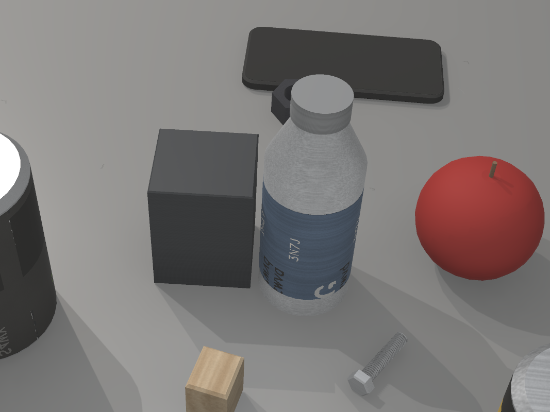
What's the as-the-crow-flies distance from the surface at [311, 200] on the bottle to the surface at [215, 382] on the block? 4 inches
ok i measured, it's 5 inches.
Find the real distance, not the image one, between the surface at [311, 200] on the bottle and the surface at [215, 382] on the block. 5 inches
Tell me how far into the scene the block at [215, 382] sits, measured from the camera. 22.2 inches
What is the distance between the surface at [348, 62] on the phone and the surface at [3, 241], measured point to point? 16.2 inches
